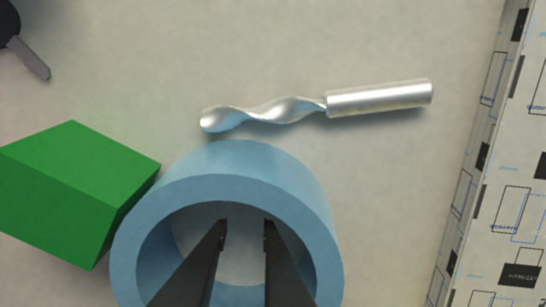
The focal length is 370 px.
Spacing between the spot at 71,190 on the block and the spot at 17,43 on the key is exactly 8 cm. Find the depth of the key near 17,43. 16 cm
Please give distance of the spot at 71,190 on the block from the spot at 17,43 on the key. 8 cm
